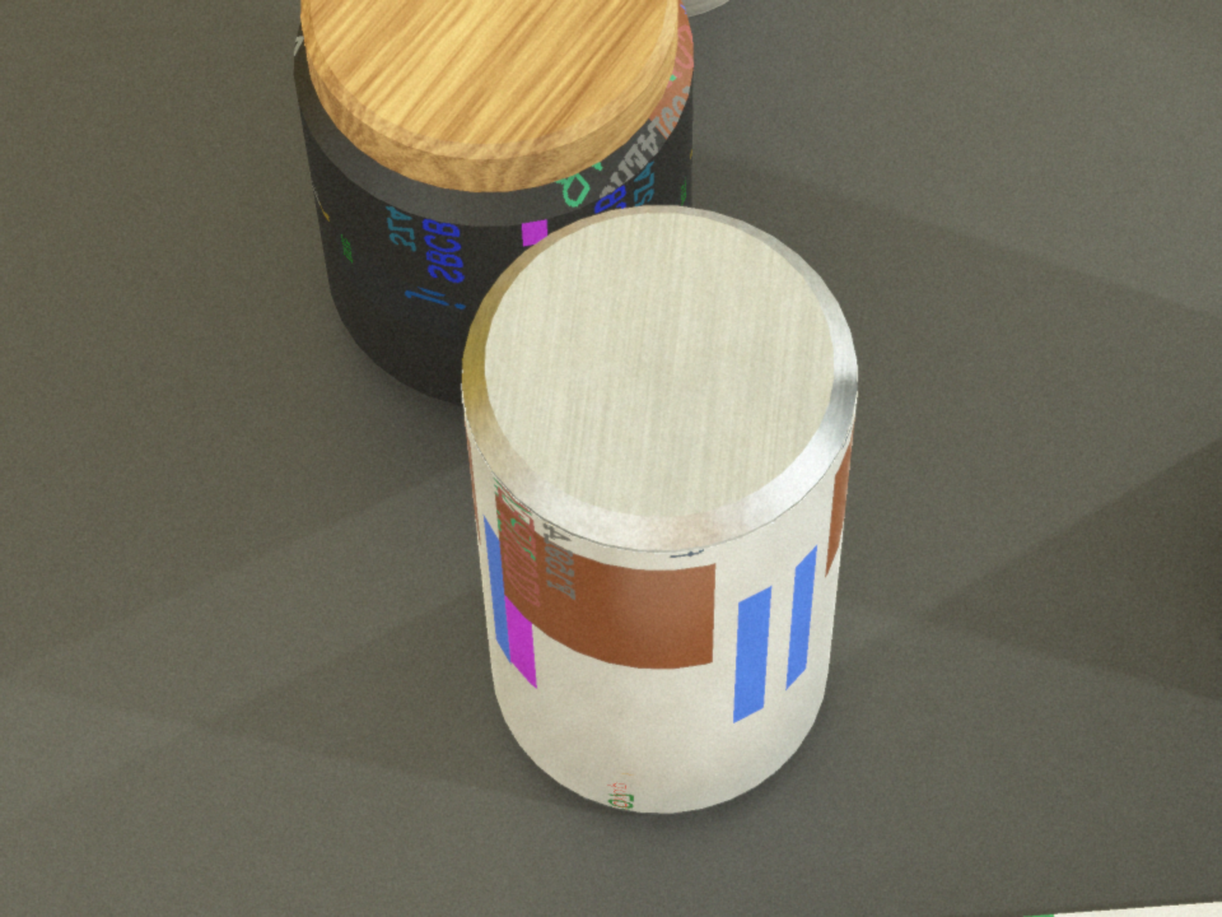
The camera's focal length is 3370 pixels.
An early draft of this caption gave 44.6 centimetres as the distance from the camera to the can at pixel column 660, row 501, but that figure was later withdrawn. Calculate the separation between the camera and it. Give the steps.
Actual span ≈ 6.3 cm
Edges: (475, 510), (844, 510)
Span in the image = 844 - 475 = 369 px
Distance from the camera = focal length × actual span / span in the image = 3370 × 6.3 / 369 = 57.5 cm
